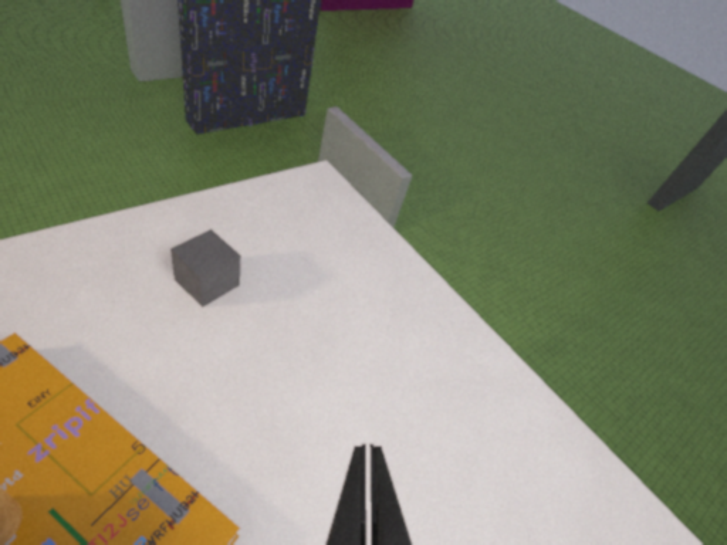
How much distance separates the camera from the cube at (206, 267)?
~39.6cm
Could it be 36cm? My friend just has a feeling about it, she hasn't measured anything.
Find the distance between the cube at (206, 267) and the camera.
~39.6cm
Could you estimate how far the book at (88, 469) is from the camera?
~29.4cm
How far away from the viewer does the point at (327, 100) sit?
~211.4cm
